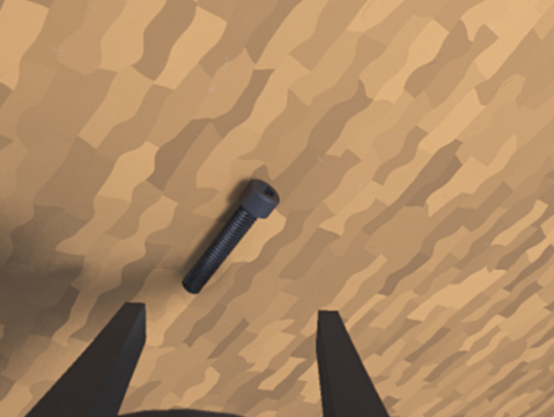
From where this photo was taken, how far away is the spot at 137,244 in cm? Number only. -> 20.1
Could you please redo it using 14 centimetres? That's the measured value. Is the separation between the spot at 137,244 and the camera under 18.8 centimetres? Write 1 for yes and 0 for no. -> 1
